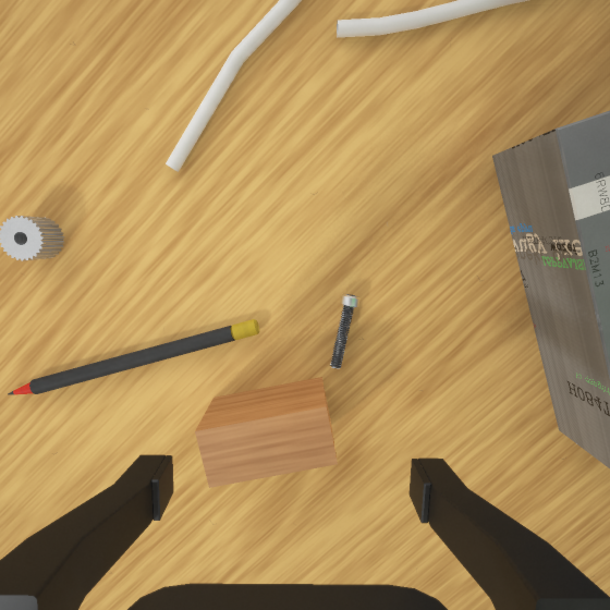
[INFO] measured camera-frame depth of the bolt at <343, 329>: 20.3 centimetres.
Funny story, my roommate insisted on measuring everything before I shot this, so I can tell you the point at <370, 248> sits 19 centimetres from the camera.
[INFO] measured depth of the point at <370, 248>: 19 centimetres.
